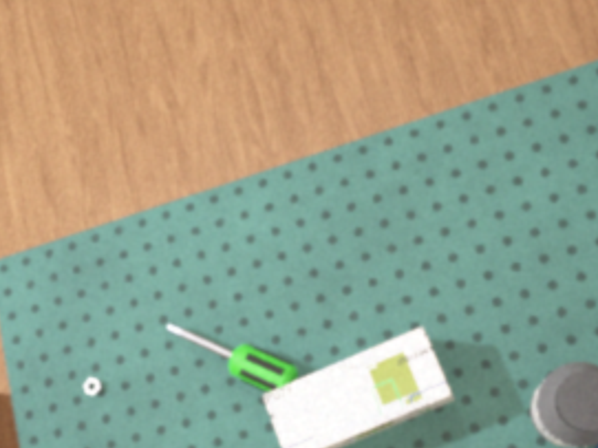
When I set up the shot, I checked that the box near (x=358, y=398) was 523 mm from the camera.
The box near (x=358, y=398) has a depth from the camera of 523 mm.
